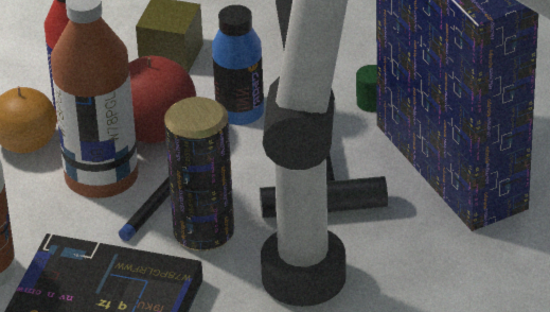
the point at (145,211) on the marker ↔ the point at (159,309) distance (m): 0.14
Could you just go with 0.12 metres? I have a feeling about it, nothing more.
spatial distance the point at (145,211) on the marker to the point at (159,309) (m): 0.14
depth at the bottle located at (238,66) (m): 2.1
